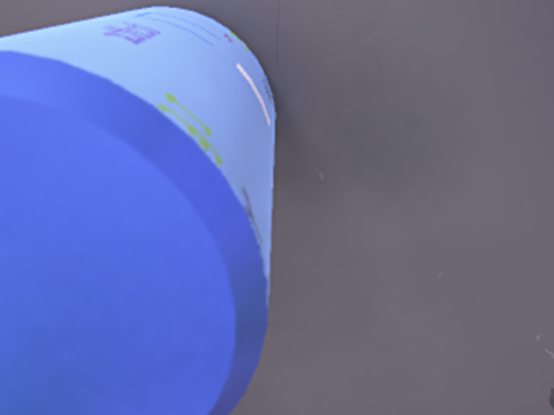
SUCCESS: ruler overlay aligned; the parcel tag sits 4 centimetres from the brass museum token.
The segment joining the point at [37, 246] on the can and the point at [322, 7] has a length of 13 centimetres.
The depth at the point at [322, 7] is 18 centimetres.
